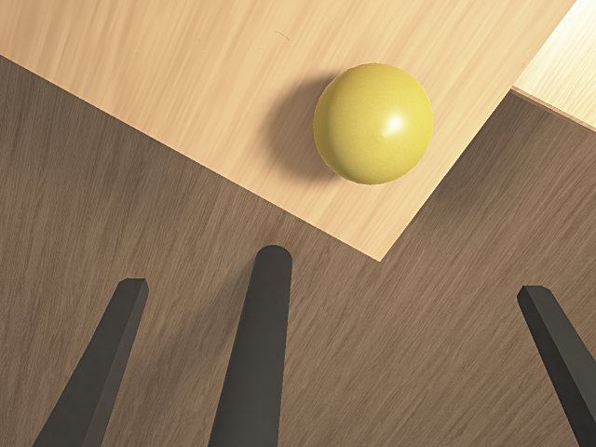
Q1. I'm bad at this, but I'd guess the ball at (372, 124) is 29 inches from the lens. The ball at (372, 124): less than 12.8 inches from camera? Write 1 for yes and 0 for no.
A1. 1

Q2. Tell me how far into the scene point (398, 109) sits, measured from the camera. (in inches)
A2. 8.3

